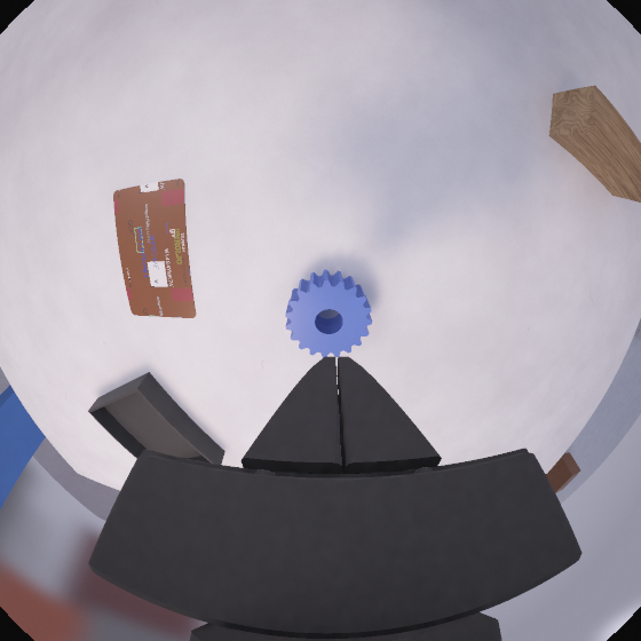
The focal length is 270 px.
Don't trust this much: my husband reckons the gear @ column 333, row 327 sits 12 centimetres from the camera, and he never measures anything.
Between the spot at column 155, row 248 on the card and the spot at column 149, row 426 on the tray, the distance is 17.7 centimetres.
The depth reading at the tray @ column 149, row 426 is 20.9 centimetres.
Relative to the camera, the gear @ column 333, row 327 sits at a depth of 14.8 centimetres.
